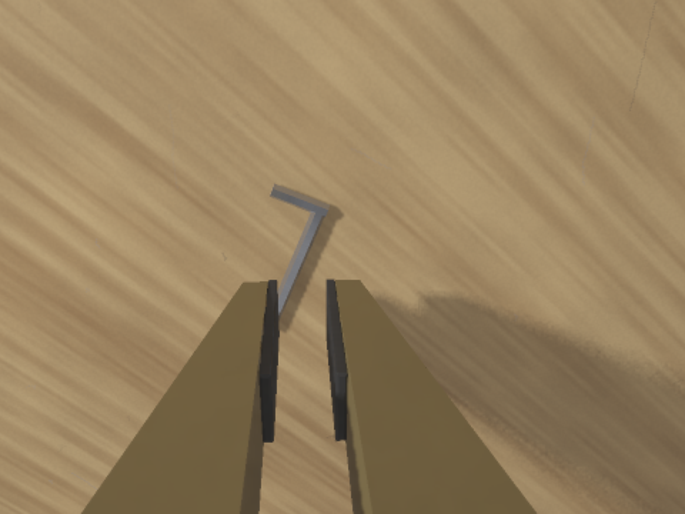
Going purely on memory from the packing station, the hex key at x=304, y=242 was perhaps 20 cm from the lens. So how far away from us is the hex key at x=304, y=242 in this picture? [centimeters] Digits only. 14.7
